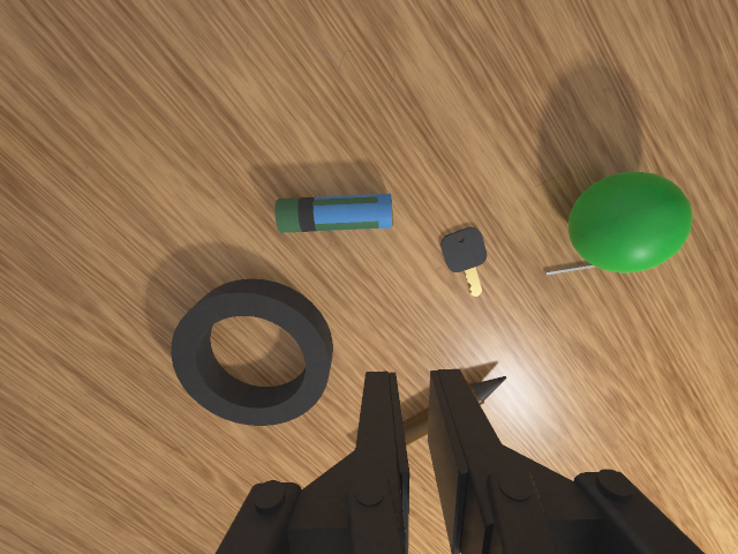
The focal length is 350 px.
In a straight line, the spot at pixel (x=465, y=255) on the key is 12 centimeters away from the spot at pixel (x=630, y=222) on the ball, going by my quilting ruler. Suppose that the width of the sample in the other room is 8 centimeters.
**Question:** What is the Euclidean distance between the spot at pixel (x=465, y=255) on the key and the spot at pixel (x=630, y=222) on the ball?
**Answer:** 12 centimeters

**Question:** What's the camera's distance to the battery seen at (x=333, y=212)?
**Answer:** roughly 27.8 centimeters

